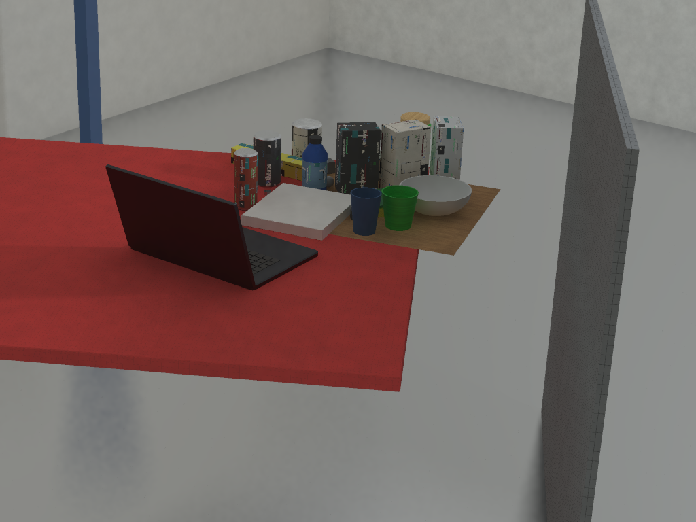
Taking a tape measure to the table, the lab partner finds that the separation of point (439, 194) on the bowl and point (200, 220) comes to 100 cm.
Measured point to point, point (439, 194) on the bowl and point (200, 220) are 100 cm apart.
